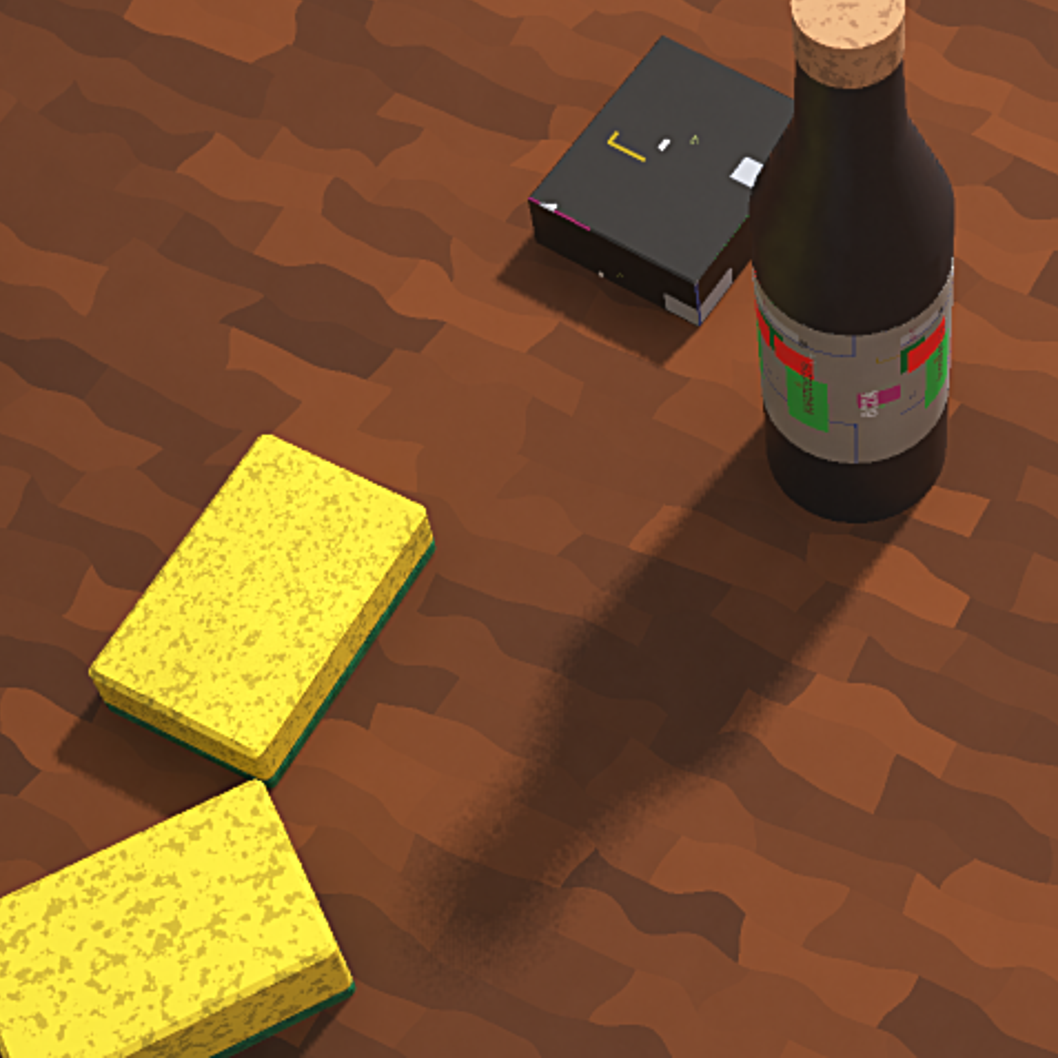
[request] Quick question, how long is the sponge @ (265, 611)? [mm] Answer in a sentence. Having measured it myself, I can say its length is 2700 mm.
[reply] About 99 mm, going by the photo. Is 2700 mm a typo?
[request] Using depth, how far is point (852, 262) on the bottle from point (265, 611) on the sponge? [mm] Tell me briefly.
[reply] ~224 mm
